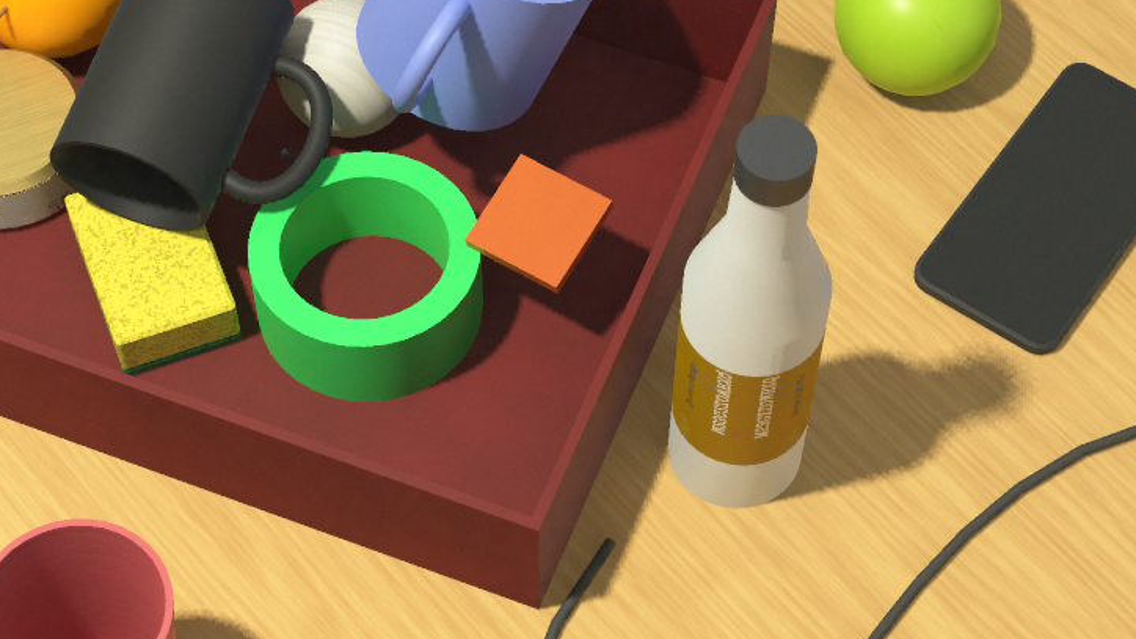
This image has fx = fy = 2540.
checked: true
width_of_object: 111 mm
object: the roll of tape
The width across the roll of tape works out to 111 mm.
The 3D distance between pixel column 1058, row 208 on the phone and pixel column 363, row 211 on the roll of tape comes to 359 mm.
